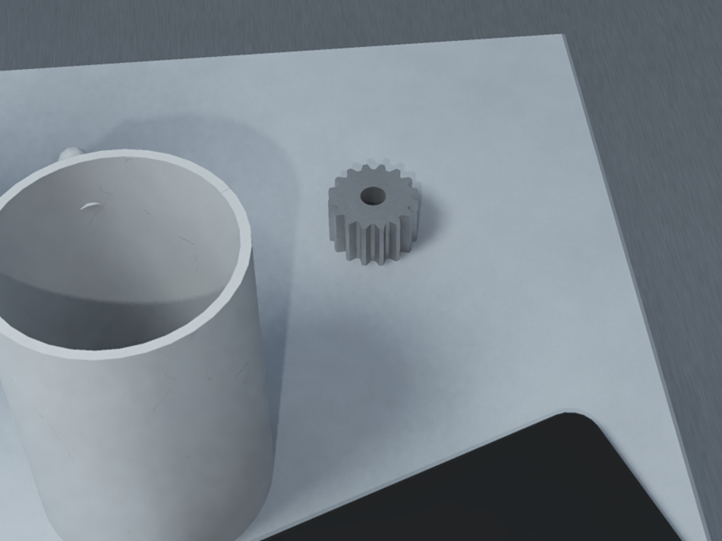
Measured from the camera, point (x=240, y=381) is 40.2 cm away.
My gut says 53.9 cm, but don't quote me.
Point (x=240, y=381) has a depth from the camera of 40.2 cm.
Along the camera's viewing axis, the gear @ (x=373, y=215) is 51.6 cm out.
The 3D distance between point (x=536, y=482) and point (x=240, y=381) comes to 11.1 cm.
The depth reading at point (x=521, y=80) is 59.4 cm.
